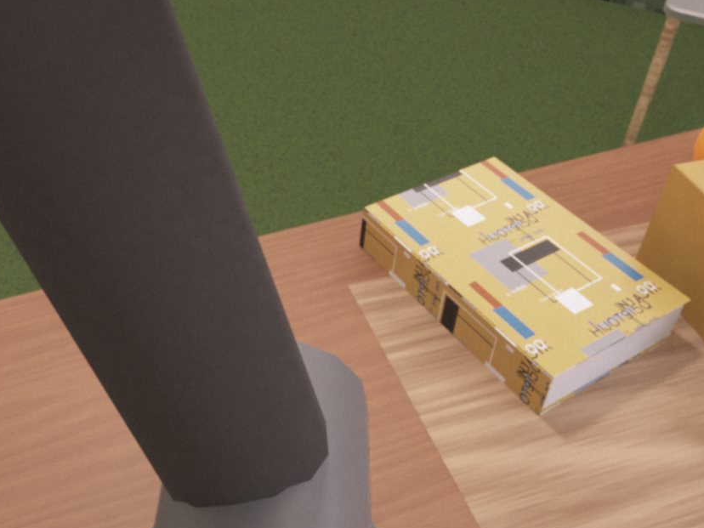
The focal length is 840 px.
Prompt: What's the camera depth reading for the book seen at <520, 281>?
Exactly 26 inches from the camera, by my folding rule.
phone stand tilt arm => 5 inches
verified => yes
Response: 26 inches

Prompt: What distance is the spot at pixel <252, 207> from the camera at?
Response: Approx. 102 inches

